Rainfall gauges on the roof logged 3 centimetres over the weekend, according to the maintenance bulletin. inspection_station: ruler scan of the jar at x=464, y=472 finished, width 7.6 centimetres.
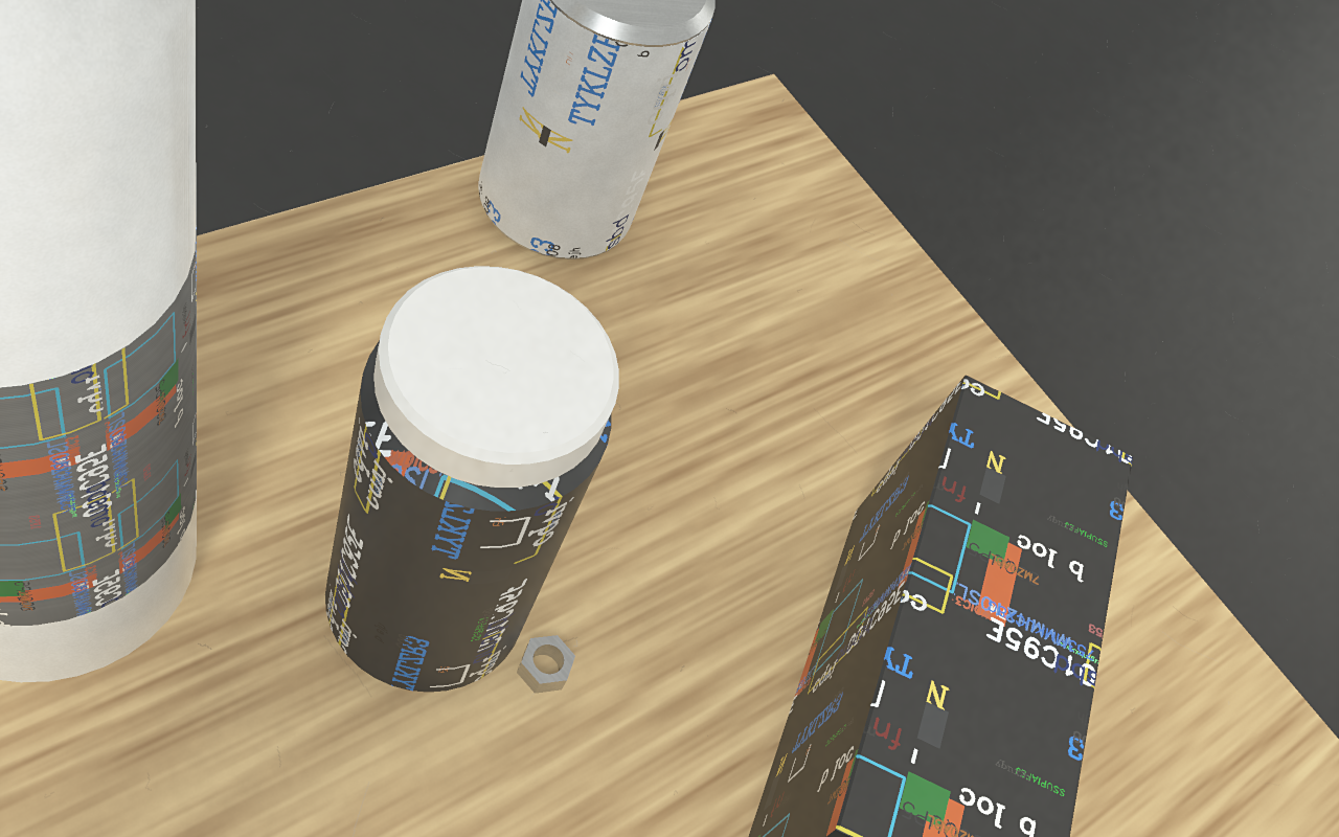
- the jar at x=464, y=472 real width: 7.6 centimetres.
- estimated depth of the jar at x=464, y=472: 38.6 centimetres.
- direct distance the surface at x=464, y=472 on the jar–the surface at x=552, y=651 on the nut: 17.1 centimetres.
